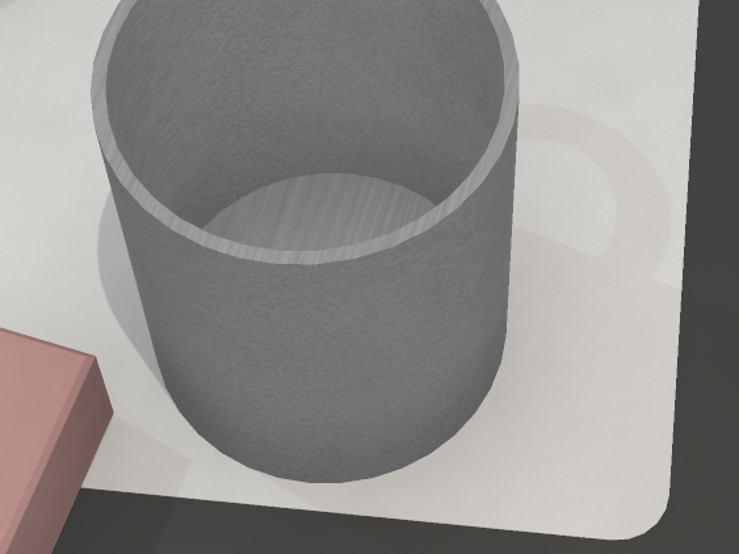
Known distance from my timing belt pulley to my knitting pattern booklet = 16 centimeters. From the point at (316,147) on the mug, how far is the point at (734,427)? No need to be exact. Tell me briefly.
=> Just about 12 centimeters.
